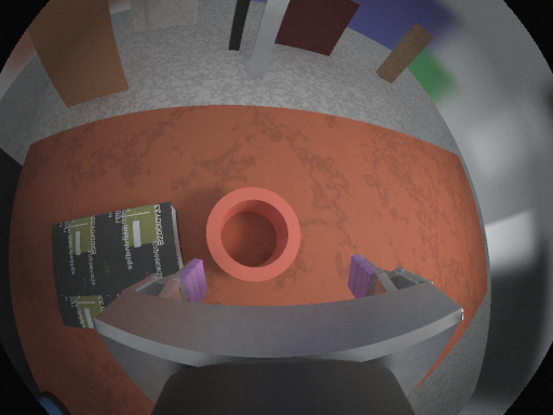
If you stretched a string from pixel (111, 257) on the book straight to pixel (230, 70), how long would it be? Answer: about 159.6cm
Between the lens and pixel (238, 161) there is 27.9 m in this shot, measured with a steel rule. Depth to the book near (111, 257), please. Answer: about 16cm
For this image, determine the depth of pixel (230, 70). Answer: about 123.9cm
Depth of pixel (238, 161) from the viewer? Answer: It looks closer to 27.9cm, so I'd double-check that 27.9 m.
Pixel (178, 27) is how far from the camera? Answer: about 133.7cm
